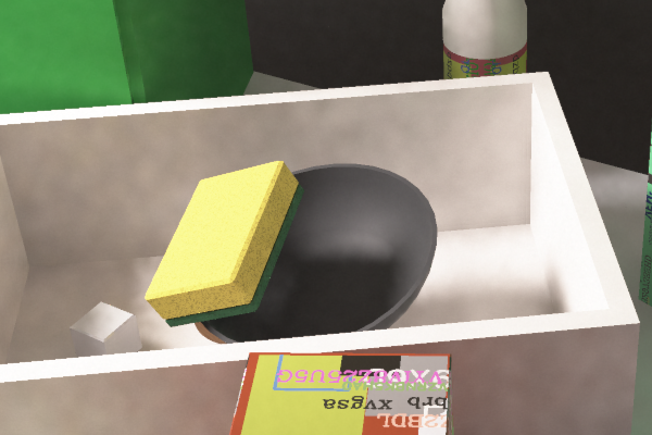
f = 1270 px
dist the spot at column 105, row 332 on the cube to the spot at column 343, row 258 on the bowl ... 6 inches
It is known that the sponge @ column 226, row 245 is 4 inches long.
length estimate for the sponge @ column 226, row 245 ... 4 inches
